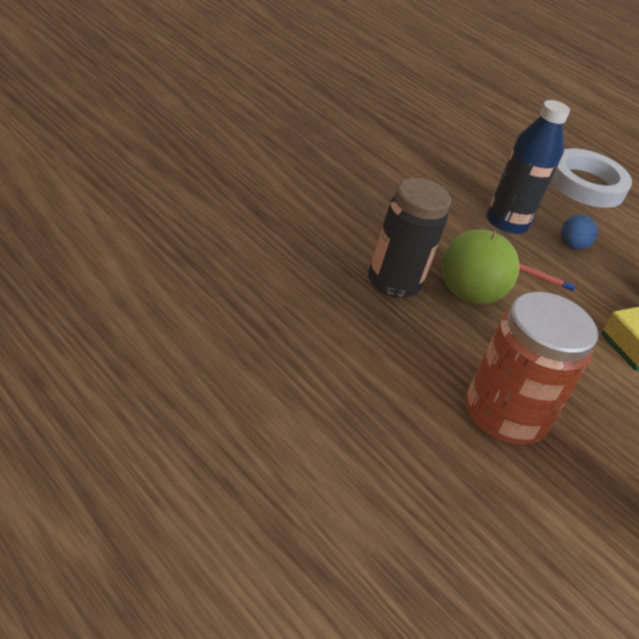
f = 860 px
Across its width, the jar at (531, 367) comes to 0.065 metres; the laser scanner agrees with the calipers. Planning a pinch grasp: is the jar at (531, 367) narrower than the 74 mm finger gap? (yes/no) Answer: yes
